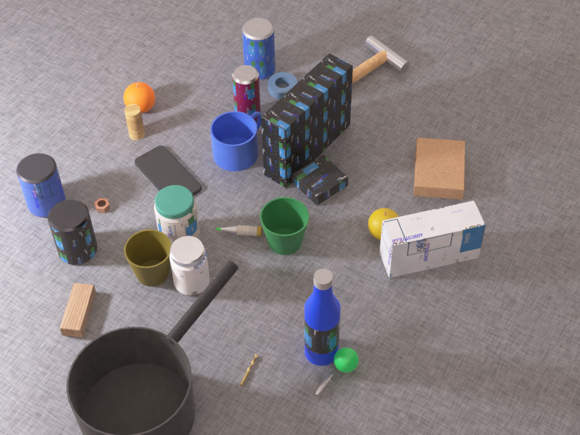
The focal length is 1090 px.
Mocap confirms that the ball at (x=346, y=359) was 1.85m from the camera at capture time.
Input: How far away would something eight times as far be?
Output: 14.8m.
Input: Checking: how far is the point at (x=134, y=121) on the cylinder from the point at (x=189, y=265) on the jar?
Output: 0.4m.
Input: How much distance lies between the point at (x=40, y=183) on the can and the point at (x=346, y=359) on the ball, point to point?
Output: 0.66m.
